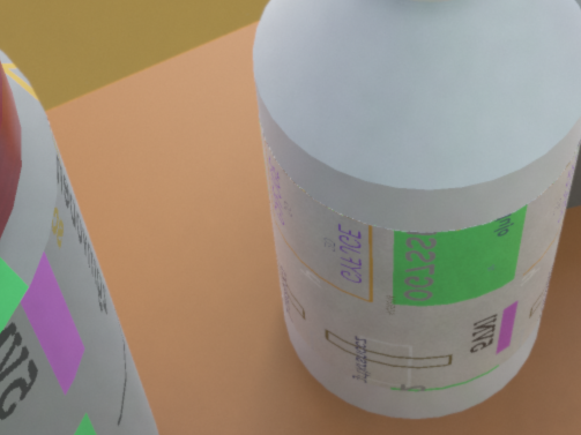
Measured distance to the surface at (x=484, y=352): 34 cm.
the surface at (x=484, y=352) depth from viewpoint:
34 cm
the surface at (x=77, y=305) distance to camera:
24.7 cm
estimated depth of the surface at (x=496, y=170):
26.7 cm
